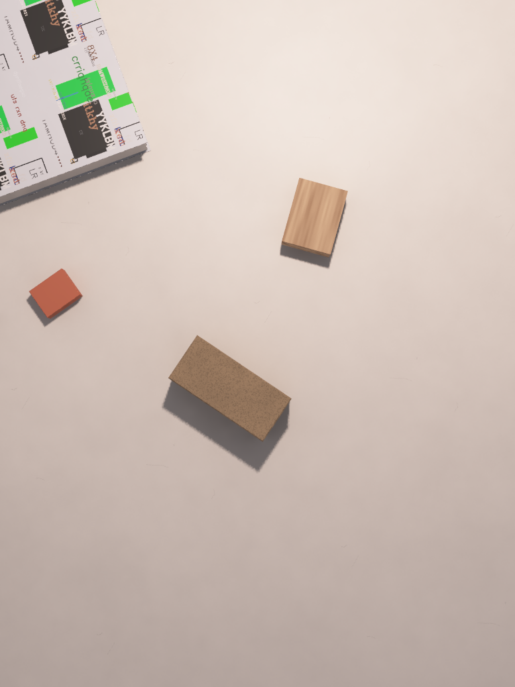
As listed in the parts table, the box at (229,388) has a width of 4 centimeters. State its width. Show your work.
True size = 4.0 cm (as stated)
Answer: 4.0 cm
